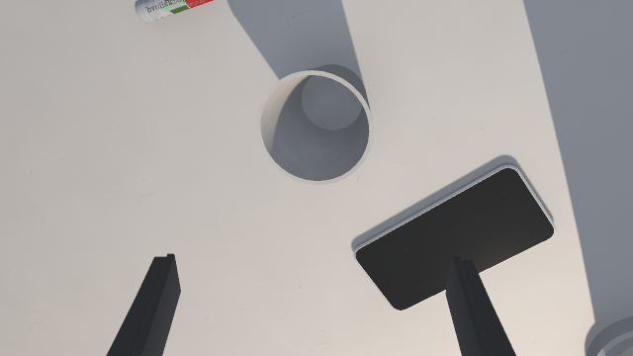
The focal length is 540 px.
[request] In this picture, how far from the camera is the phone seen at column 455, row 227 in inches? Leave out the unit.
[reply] 17.7
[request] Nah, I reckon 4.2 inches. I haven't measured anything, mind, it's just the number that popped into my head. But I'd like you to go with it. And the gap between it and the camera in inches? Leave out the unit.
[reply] 17.7
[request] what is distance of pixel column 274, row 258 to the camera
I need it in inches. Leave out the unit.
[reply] 19.7
